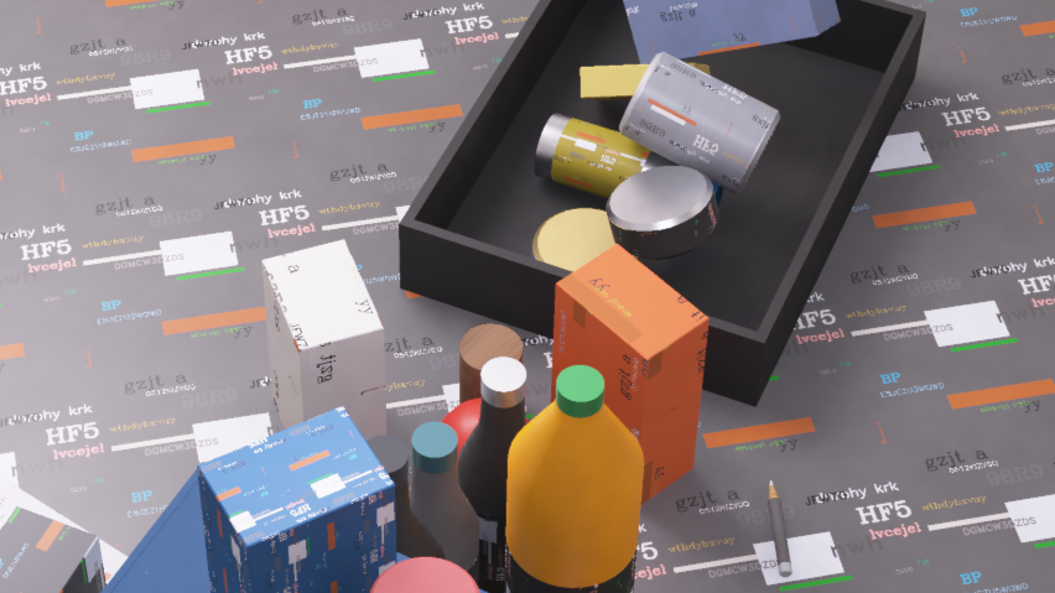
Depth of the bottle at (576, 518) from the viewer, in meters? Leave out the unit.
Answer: 1.75
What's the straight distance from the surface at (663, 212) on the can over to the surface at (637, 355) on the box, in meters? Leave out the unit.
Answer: 0.23
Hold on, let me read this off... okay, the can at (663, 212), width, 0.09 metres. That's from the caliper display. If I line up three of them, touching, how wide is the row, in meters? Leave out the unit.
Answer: 0.27
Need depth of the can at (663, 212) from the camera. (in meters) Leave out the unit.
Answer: 2.3
